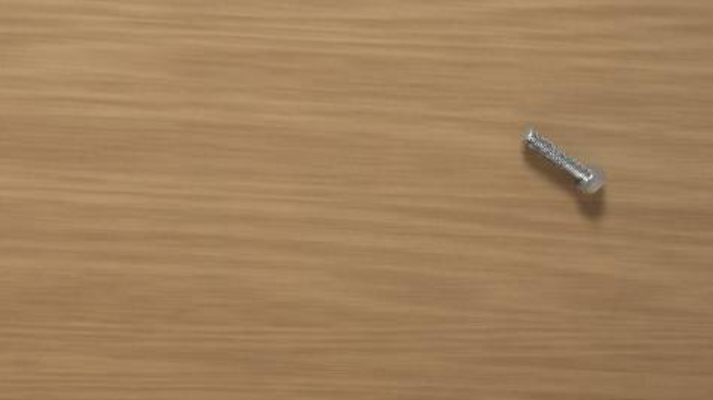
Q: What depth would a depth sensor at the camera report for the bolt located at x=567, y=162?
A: 21.9 centimetres
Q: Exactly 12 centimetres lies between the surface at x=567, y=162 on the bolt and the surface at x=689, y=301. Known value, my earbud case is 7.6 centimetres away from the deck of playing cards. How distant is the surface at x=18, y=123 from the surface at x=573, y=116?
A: 22.3 centimetres
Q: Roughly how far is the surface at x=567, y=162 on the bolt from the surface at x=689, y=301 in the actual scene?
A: 12 centimetres
